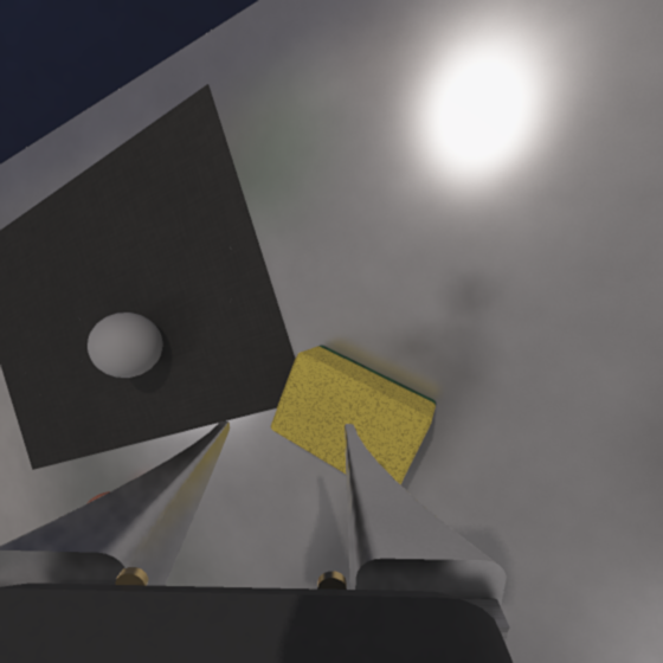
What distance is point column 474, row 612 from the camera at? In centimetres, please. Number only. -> 5
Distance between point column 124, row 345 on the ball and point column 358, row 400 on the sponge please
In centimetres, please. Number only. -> 18
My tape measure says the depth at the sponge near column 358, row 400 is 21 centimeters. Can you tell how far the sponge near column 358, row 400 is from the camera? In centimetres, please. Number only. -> 21
